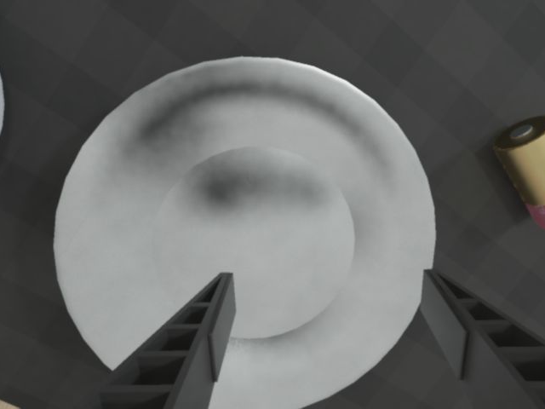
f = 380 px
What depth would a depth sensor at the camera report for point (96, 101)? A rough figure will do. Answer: ~8 inches
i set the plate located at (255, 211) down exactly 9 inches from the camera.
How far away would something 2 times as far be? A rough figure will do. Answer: 18 inches
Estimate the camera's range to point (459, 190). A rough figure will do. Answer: ~10 inches
